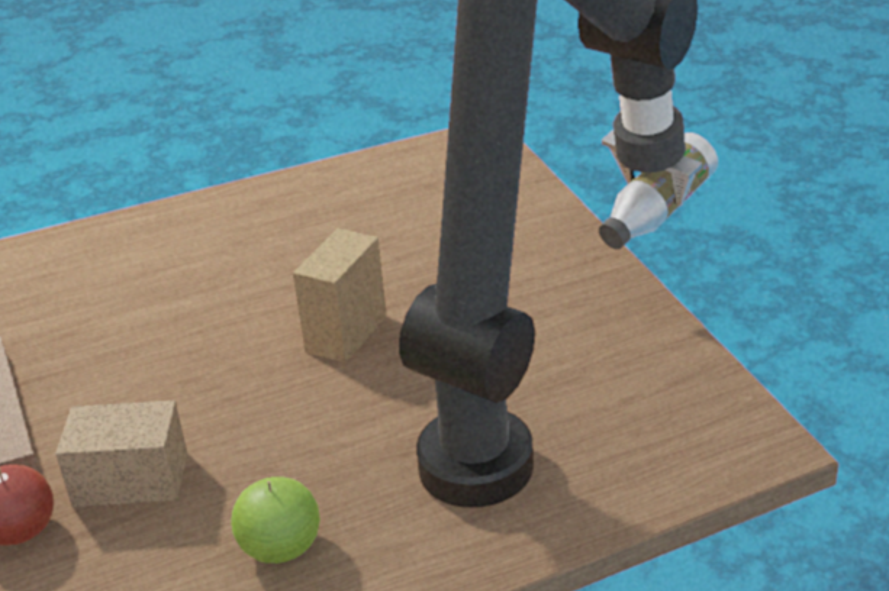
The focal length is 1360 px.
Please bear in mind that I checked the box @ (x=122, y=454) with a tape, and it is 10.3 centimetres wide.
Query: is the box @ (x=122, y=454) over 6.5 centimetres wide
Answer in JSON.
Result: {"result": true}
